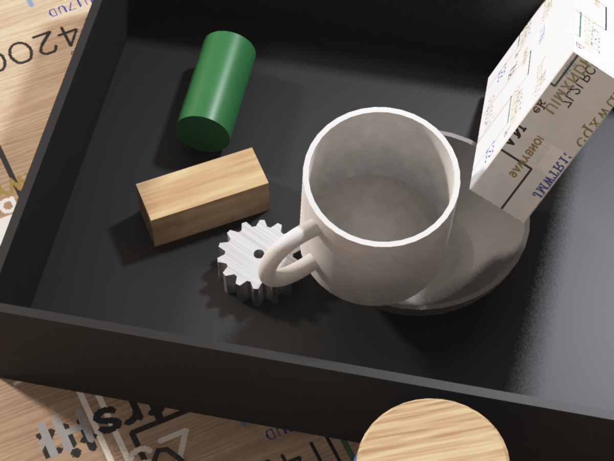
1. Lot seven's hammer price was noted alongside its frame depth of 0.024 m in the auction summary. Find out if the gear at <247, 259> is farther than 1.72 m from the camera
no
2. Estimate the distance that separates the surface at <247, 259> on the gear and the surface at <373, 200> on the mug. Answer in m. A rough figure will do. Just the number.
0.09
